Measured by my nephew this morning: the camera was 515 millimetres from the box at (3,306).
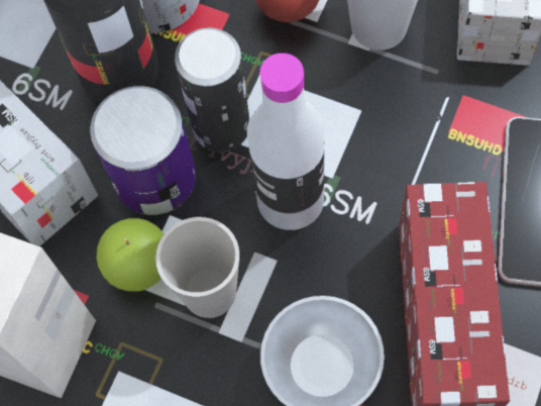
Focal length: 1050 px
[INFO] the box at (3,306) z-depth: 515 millimetres
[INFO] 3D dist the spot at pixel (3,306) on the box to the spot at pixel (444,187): 255 millimetres
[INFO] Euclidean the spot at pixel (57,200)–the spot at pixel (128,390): 124 millimetres
